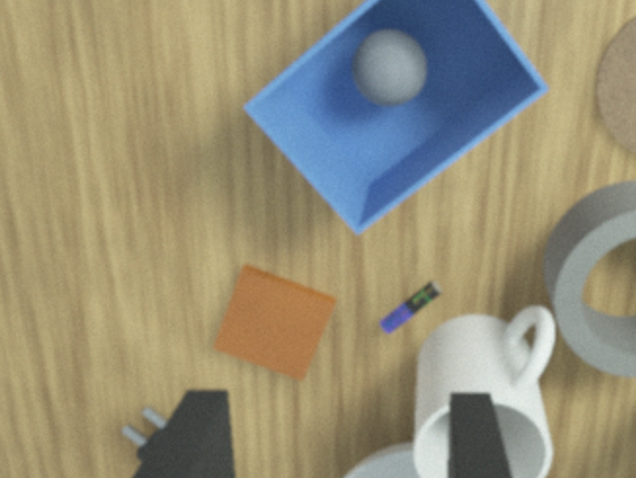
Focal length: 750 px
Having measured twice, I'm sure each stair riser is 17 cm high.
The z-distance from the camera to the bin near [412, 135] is 42.8 cm.
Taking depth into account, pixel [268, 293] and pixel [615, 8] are 26.2 cm apart.
